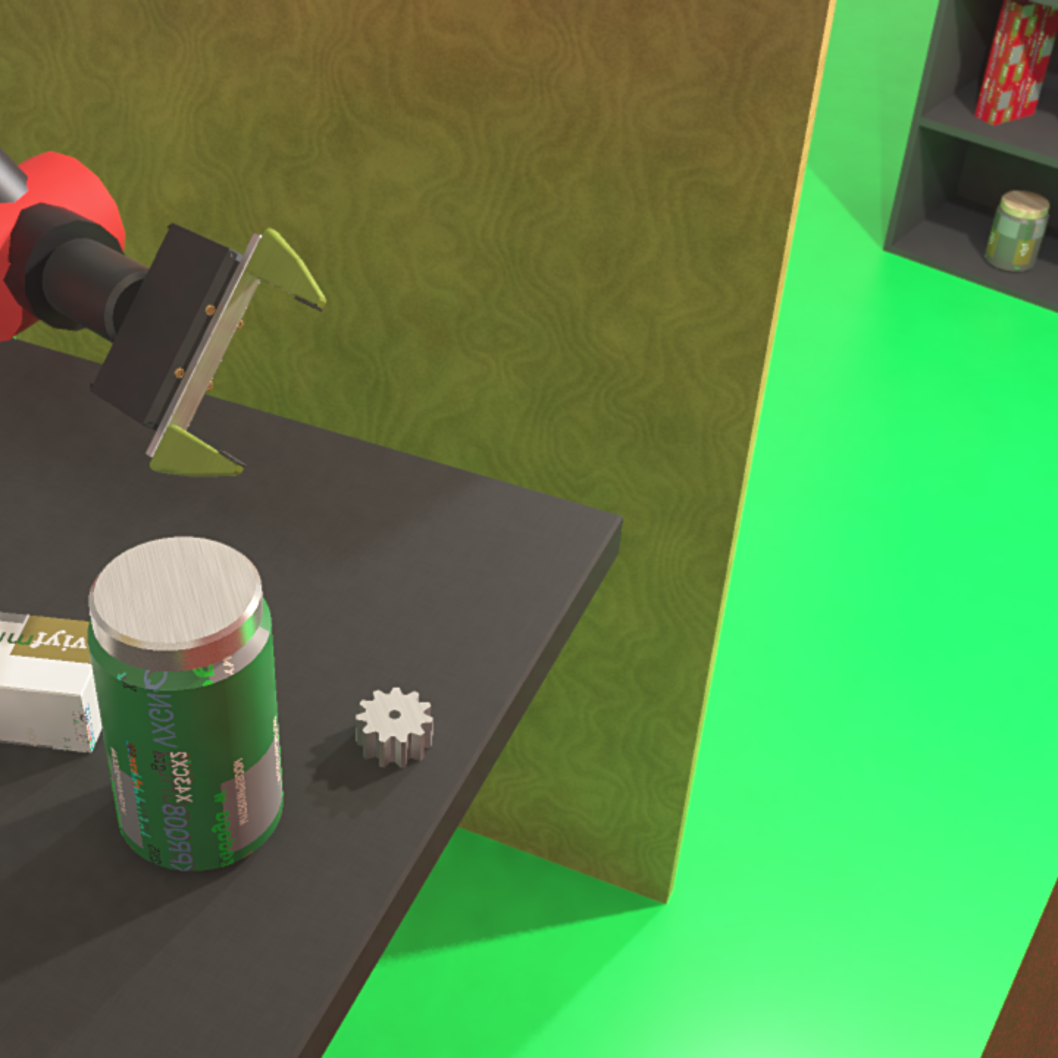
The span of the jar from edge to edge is 6.9 centimetres.
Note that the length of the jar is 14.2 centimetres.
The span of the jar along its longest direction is 14.2 centimetres.
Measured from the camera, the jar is 58.8 centimetres away.
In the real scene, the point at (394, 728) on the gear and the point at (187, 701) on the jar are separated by 13.9 centimetres, point to point.
